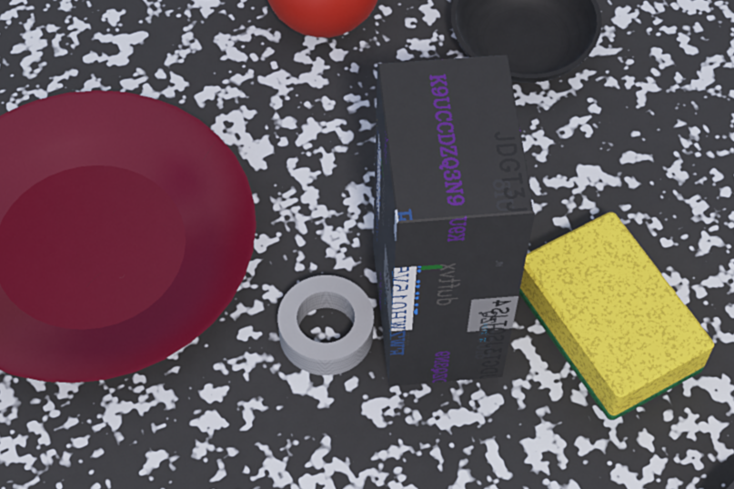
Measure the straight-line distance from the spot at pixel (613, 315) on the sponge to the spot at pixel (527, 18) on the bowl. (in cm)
Around 23 centimeters.
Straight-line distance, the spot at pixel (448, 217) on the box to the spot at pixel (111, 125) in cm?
Around 29 centimeters.
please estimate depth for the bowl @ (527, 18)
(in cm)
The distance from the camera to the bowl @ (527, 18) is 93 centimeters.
93 centimeters.
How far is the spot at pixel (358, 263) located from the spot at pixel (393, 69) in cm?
Around 17 centimeters.
